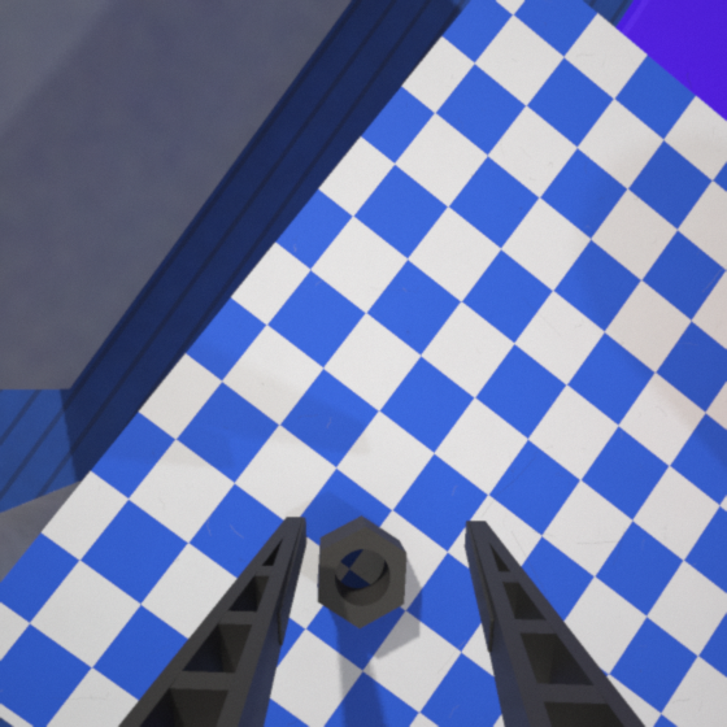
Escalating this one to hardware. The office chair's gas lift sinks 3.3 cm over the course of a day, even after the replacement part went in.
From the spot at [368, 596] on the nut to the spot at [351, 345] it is 7.8 cm.
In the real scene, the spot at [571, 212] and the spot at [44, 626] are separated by 21.4 cm, point to point.
